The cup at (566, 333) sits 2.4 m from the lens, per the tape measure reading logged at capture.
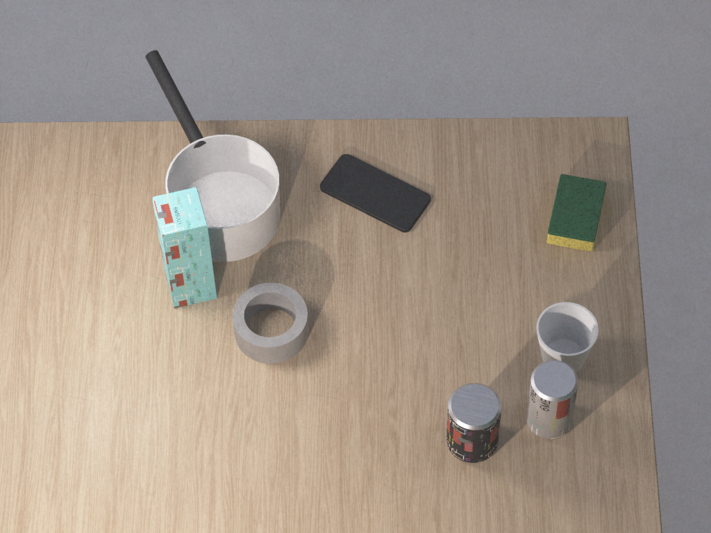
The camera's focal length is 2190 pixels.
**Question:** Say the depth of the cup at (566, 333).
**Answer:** 2.4 m

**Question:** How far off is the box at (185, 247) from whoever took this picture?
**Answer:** 2.34 m

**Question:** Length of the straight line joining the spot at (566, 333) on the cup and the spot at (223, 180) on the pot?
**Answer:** 0.44 m

